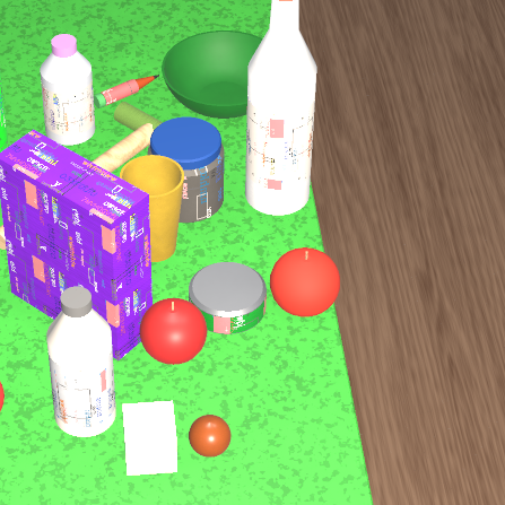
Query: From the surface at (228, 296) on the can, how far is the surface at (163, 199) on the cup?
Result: 0.13 m
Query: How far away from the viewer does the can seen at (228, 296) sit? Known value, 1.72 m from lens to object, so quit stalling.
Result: 1.72 m
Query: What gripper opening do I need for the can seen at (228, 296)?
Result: 0.08 m
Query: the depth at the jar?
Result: 1.79 m
